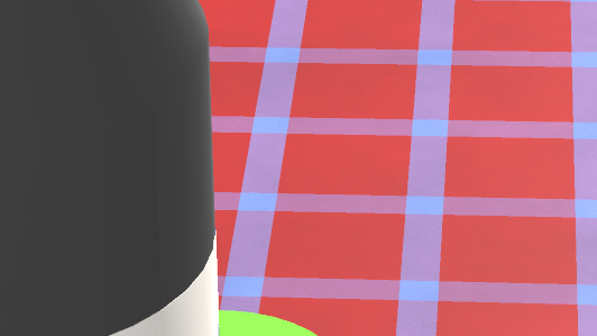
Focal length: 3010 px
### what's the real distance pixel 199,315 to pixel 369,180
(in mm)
342 mm

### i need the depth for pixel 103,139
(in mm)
443 mm

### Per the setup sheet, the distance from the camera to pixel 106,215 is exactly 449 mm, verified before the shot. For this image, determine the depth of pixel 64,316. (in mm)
452 mm

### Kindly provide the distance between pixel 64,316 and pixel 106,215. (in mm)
17 mm

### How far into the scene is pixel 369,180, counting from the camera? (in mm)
816 mm

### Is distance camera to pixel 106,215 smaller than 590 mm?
Yes

